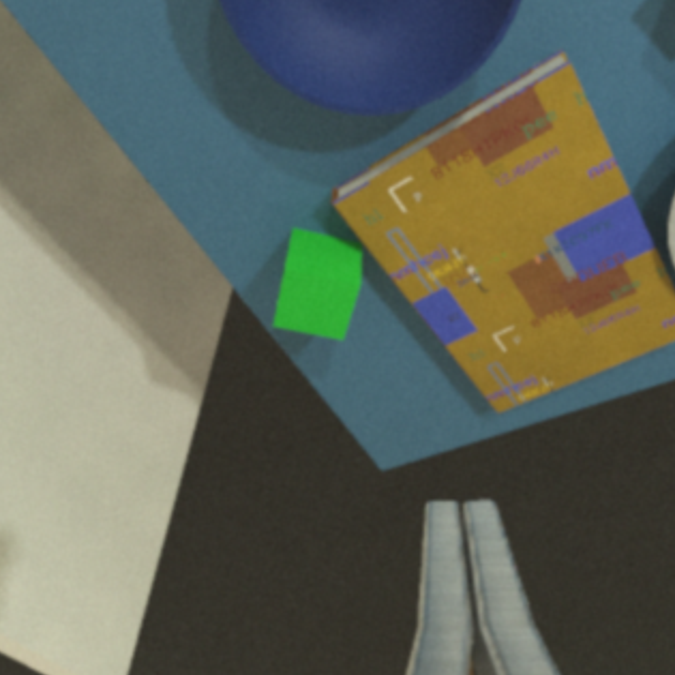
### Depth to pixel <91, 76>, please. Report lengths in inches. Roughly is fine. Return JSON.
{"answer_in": 13}

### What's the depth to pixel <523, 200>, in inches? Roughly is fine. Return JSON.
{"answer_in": 13}

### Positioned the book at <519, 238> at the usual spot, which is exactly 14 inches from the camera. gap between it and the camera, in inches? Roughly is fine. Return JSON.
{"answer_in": 14}

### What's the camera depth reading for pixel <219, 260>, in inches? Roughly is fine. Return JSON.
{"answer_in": 16}

